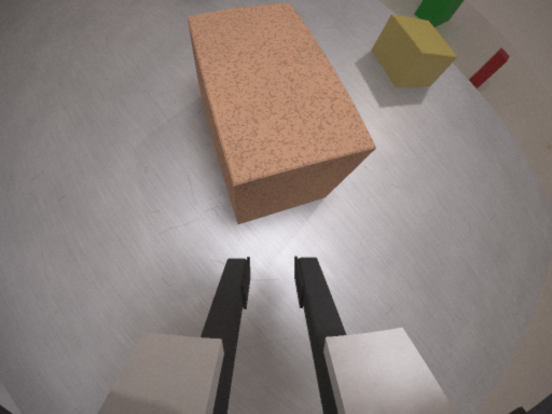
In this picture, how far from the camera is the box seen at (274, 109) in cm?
approx. 11.1 cm
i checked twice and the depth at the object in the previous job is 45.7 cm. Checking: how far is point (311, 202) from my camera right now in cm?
approx. 19.1 cm
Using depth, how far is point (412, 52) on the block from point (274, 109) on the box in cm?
approx. 18.2 cm
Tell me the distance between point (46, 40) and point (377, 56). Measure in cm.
approx. 43.2 cm
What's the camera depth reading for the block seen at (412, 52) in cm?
approx. 19.2 cm
